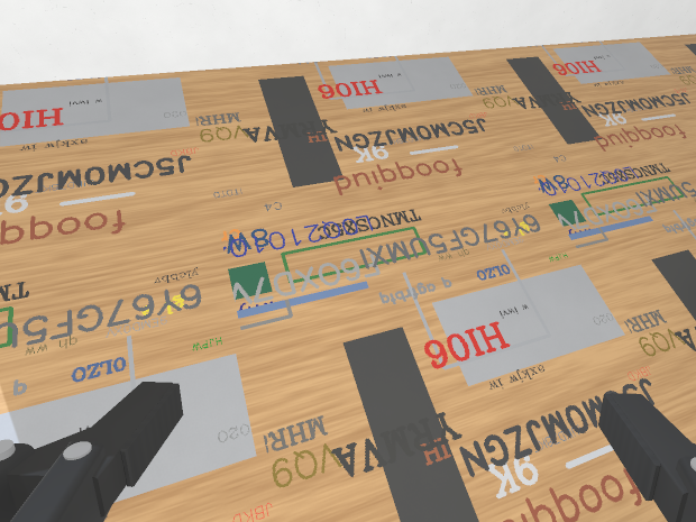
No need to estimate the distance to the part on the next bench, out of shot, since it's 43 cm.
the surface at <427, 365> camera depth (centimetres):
25
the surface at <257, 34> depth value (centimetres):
45
